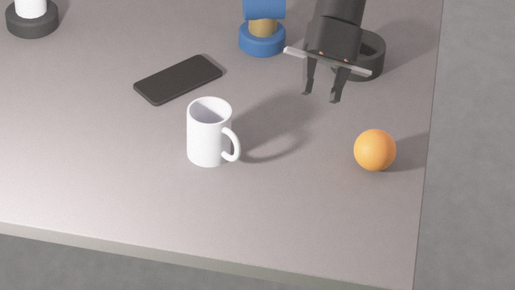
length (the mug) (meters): 0.11
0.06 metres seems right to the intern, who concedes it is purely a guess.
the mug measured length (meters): 0.11
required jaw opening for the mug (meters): 0.07
